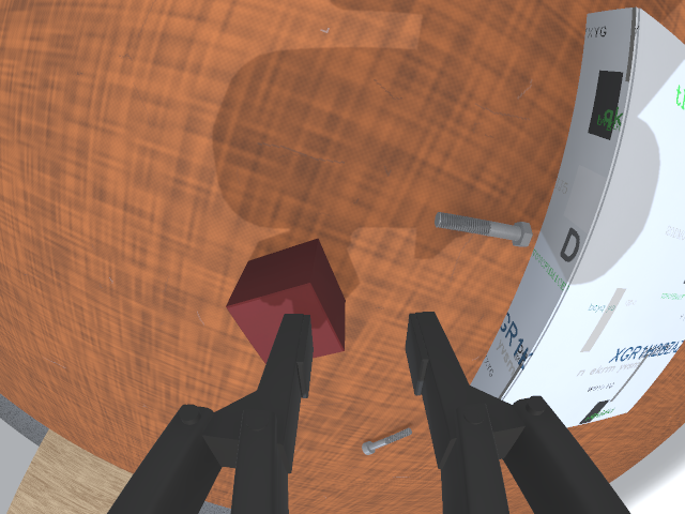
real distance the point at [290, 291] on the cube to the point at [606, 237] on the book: 11.2 cm
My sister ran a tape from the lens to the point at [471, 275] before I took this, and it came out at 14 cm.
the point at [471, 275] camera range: 14 cm
